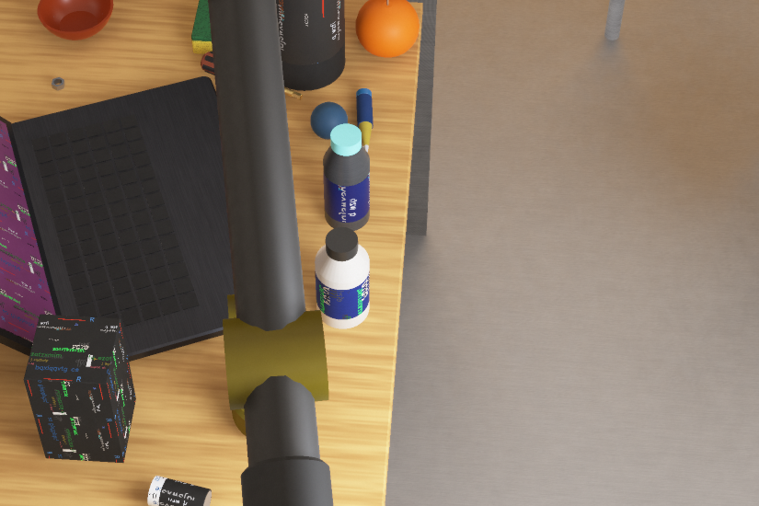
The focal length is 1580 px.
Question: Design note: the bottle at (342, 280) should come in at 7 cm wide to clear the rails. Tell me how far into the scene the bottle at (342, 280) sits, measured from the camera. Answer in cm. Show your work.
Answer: Physical span ≈ 4.9 cm
Edges: (316, 278), (369, 278)
Span in the image = 369 − 316 = 53 px
Distance = focal length × physical span ÷ span in the image = 1580 × 4.9 ÷ 53 = 146.1 cm
